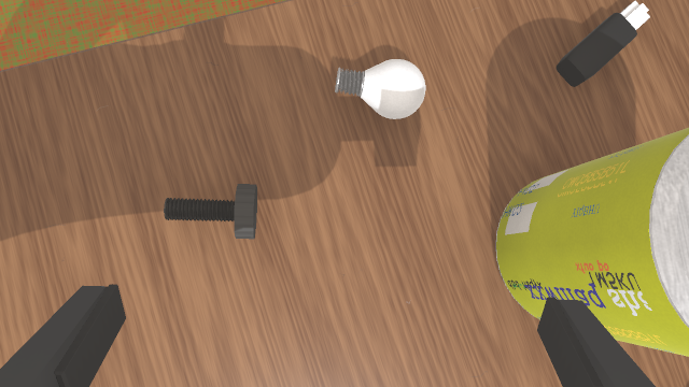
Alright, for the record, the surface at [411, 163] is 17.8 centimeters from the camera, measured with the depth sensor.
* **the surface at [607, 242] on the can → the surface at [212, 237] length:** 11.8 centimeters
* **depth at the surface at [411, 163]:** 17.8 centimeters
